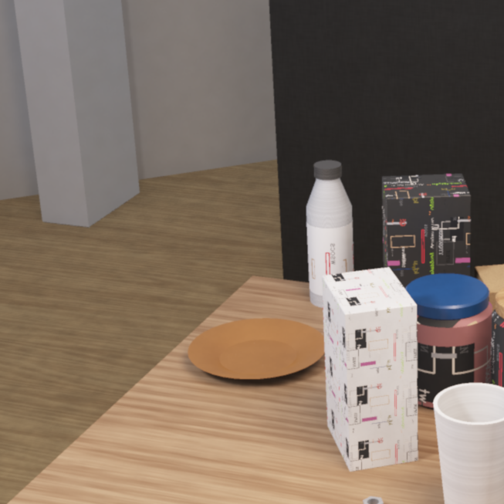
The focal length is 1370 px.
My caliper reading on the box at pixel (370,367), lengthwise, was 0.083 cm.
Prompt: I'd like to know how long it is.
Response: About 17.7 cm, going by the photo. Is 0.083 cm a typo?

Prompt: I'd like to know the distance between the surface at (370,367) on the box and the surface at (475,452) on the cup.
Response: 14.3 cm.

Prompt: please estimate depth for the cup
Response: 109.9 cm.

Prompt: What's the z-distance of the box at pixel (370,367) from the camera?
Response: 119 cm.

